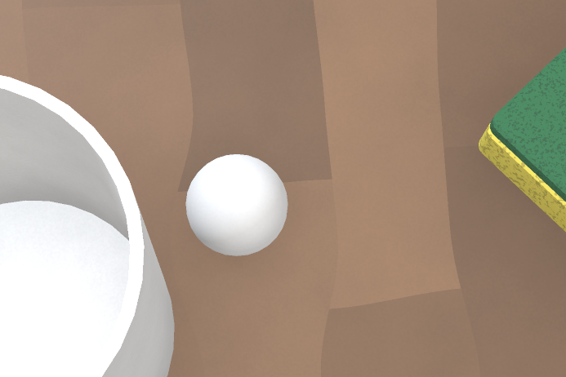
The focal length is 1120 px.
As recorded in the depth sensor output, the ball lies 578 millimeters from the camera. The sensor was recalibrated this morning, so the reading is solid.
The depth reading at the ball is 578 millimeters.
